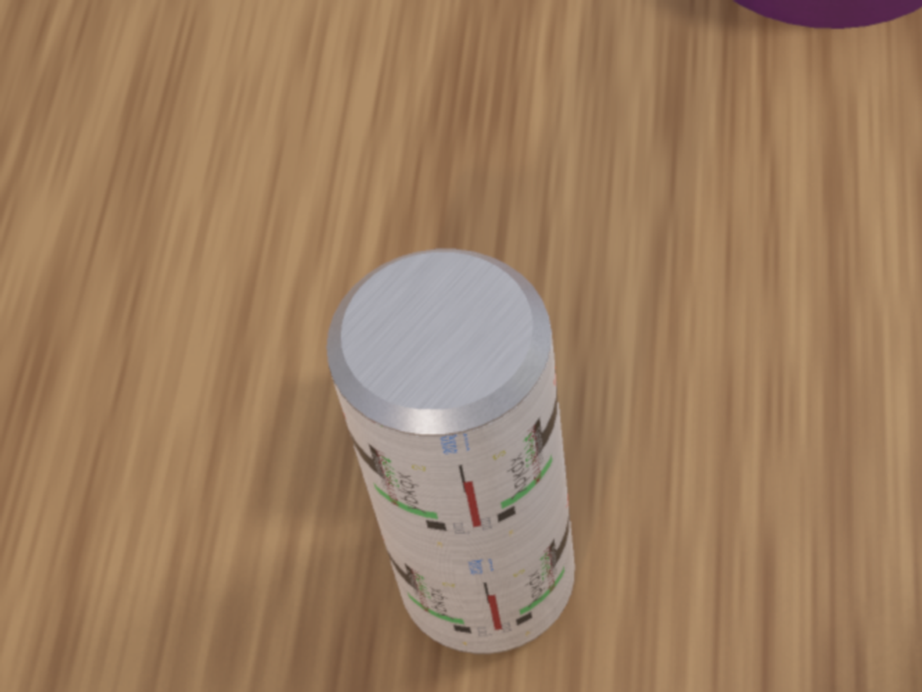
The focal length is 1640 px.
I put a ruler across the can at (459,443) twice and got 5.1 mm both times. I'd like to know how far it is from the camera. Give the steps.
5.1 mm can't be right, so I'll go by the picture.
Real span ≈ 5.1 cm
Edge pixels: (366, 481), (559, 420)
Apparent span = √((559 − 366)² + (481 − 420)²) = 202 px
Distance from the camera = focal length × real span ÷ apparent span = 1640 × 5.1 ÷ 202 = 41.4 cm
